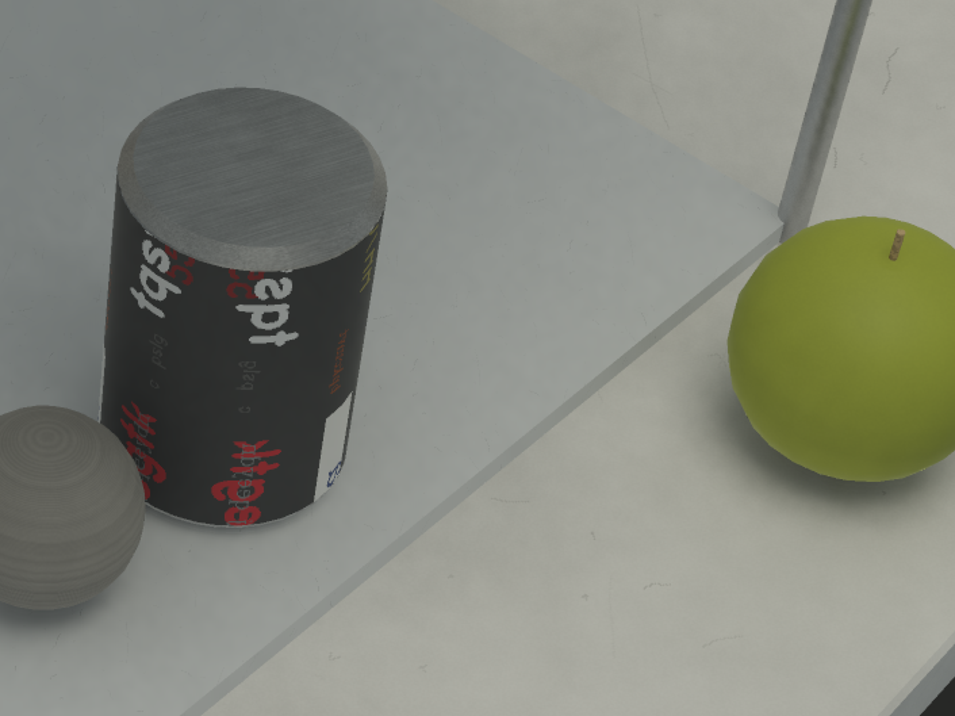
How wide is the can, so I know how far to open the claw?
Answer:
7 cm.
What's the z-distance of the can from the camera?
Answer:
85 cm.
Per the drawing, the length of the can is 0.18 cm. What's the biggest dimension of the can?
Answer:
I think there's been a mix-up: it looks like 13 cm, not 0.18 cm.
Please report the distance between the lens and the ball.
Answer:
85 cm.
